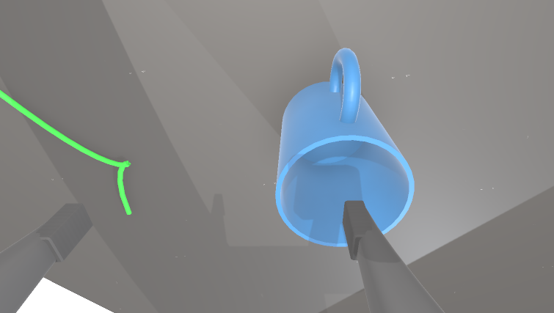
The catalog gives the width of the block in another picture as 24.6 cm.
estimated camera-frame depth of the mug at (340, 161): 29.1 cm
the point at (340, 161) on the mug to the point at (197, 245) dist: 20.9 cm
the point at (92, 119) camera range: 29 cm
